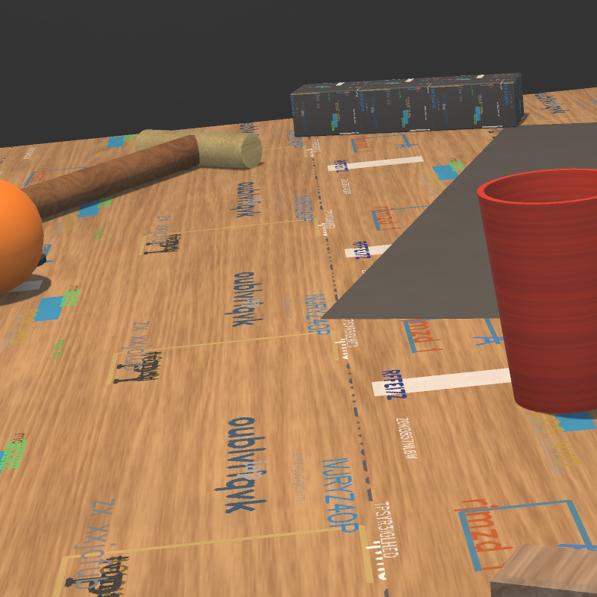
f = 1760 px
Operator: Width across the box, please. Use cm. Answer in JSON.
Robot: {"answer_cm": 4.3}
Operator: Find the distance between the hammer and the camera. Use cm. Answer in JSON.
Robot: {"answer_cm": 130.5}
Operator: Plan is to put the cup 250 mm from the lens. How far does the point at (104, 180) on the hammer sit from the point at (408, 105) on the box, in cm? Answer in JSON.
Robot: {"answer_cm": 28.2}
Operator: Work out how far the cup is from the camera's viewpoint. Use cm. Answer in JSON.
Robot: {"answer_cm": 76.3}
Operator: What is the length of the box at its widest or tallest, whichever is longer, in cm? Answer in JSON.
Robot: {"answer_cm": 19.2}
